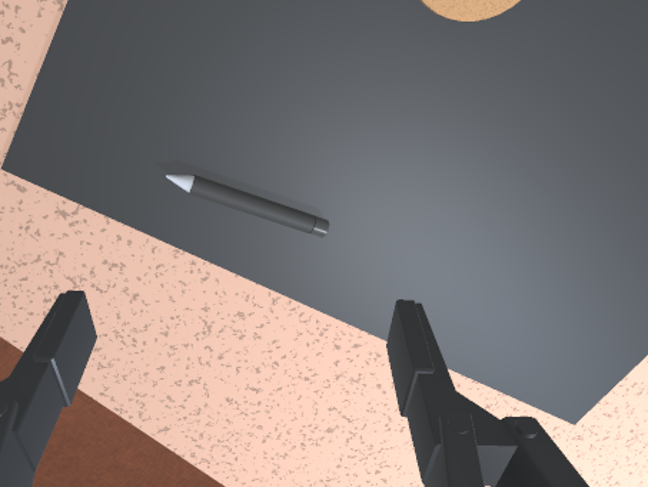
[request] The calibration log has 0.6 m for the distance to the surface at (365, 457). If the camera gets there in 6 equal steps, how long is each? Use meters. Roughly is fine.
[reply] That would be 0.1 m.
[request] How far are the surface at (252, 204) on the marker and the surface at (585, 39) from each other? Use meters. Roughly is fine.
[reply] Straight line: 0.29 m.
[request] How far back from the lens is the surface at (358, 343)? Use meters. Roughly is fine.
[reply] Depth: 0.52 m.
